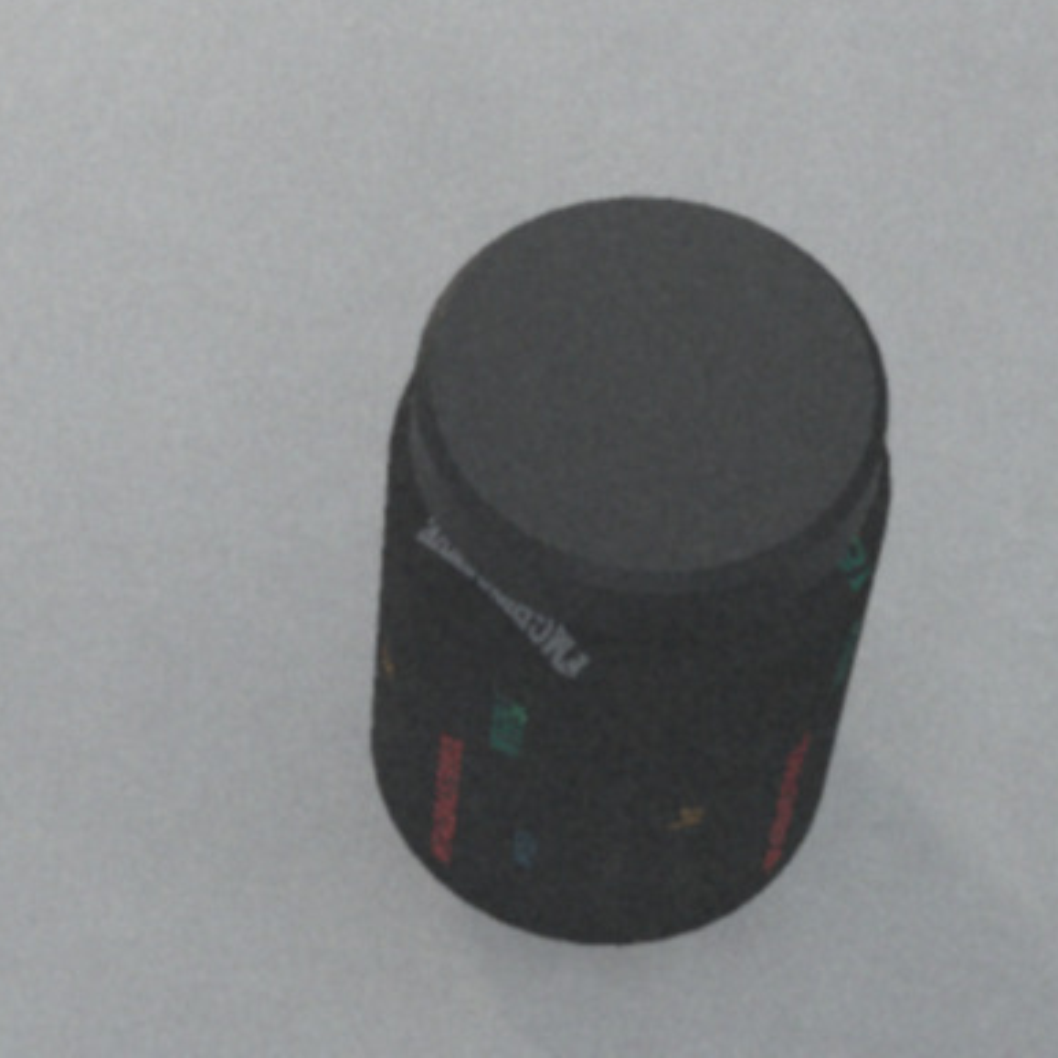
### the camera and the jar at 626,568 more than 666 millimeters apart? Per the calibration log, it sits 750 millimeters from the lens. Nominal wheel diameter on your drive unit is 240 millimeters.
Yes

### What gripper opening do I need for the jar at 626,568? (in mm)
Approx. 84 millimeters

